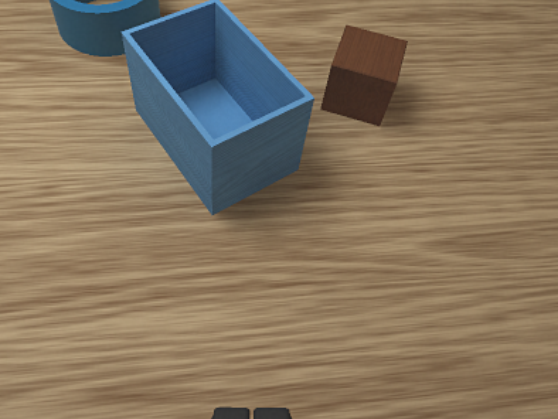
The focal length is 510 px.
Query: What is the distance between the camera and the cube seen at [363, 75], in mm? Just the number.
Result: 413
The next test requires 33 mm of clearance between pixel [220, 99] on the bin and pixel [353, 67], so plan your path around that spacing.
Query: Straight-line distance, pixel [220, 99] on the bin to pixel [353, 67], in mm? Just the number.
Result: 118
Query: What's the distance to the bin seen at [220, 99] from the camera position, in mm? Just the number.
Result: 449
